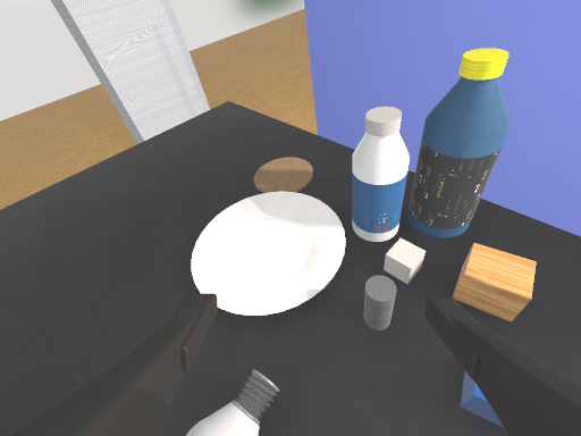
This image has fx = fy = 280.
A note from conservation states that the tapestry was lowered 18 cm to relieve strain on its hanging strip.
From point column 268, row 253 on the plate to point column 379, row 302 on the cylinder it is 15 cm.
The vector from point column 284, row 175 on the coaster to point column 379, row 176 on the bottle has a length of 20 cm.
